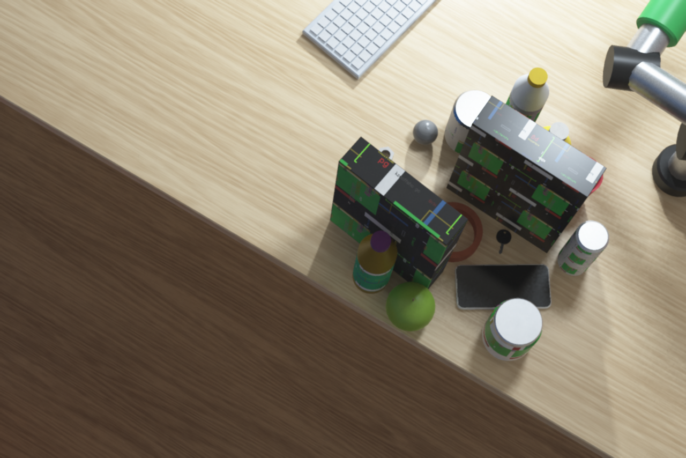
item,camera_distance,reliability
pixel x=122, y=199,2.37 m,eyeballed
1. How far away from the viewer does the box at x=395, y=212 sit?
1.75 m
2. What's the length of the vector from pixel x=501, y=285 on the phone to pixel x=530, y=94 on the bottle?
0.31 m
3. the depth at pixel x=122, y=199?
2.86 m
